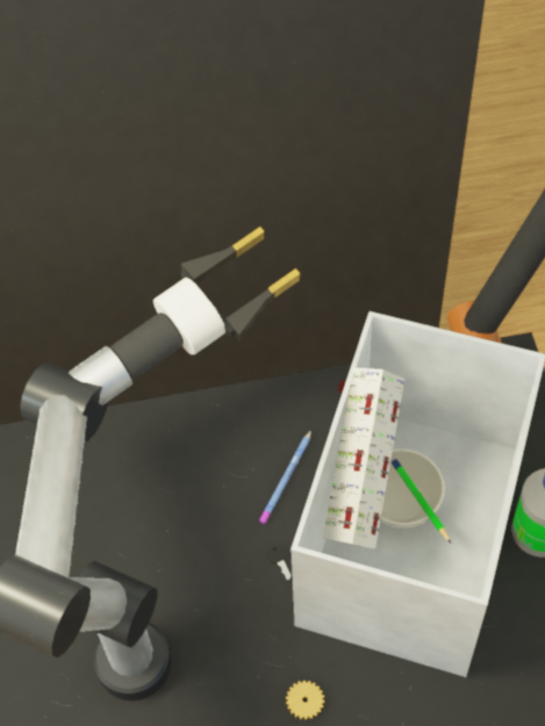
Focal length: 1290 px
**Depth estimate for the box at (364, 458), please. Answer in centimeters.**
approximately 138.1 centimetres

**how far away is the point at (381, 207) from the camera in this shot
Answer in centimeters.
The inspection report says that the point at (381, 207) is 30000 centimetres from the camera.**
30000 centimetres can't be right. It looks like about 200.3 centimetres.

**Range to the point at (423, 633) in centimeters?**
approximately 139.1 centimetres

